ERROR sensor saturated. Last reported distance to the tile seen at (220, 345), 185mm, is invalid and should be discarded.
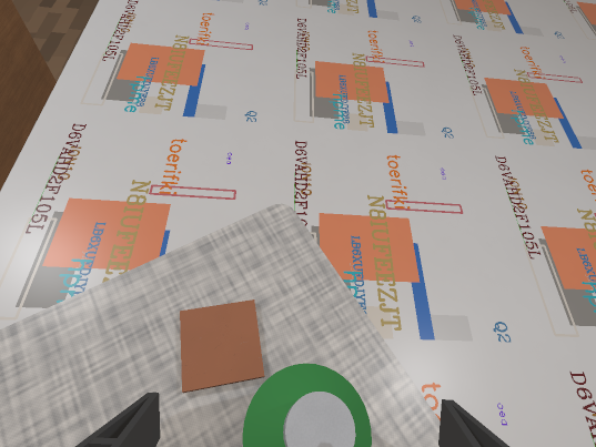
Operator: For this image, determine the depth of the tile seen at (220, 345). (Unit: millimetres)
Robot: 304
